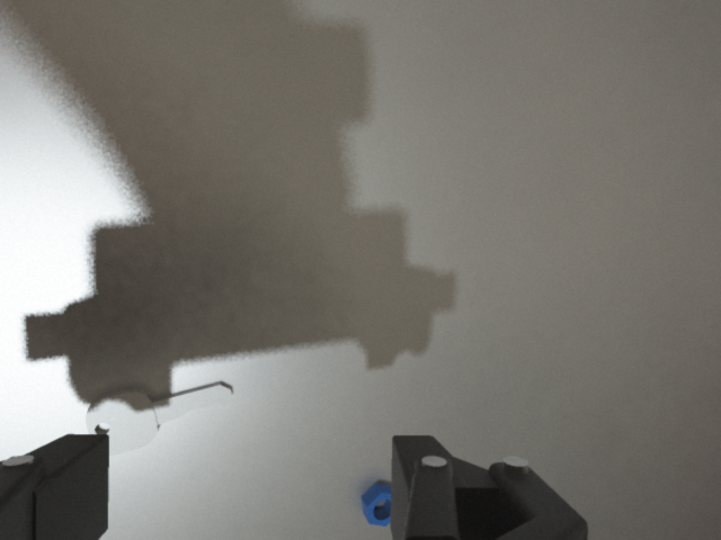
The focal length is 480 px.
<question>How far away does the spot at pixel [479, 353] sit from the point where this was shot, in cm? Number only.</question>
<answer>19.6</answer>
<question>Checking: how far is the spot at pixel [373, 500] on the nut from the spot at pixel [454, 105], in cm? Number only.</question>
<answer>15.1</answer>
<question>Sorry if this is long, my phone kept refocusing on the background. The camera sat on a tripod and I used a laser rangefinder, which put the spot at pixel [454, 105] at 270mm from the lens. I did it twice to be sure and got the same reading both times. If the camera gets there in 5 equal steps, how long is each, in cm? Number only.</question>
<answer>5.4</answer>
